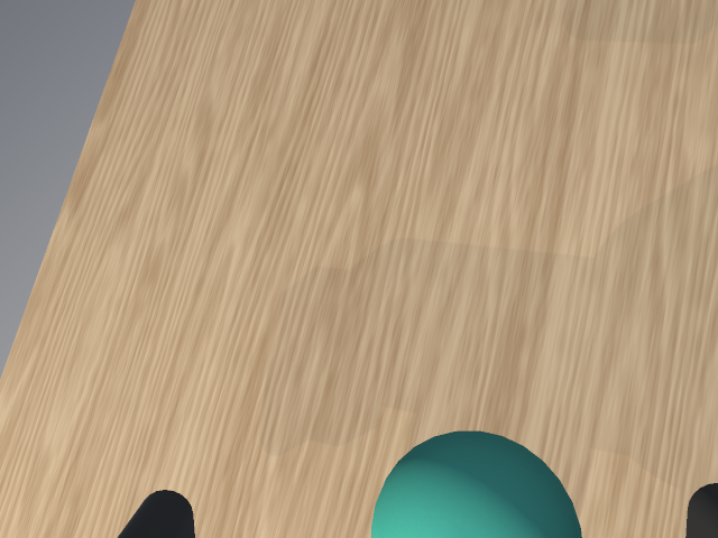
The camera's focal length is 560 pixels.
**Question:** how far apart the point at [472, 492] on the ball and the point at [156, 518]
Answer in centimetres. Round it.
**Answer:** 5cm

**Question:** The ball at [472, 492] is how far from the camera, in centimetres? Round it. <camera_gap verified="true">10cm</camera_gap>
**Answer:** 10cm

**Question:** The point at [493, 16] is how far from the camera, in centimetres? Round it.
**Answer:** 17cm

